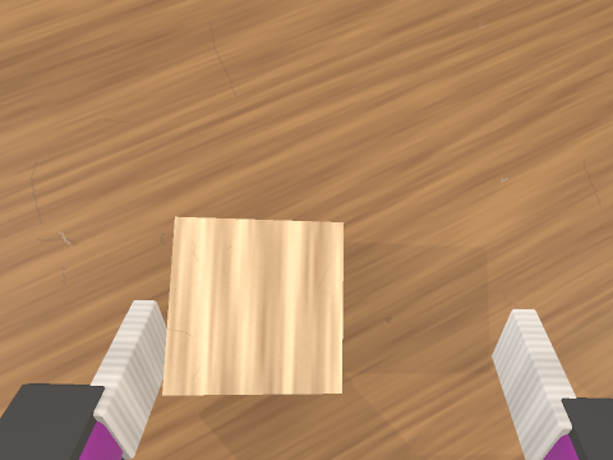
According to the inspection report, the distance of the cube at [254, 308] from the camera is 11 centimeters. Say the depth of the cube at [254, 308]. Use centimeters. 11 cm
